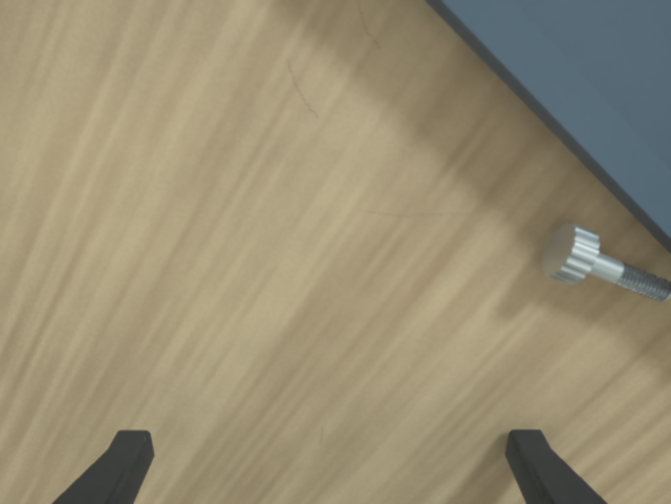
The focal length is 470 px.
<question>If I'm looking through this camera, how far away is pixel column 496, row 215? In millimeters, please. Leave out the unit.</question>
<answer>103</answer>
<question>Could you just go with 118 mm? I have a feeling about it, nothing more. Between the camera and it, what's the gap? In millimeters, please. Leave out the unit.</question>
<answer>103</answer>
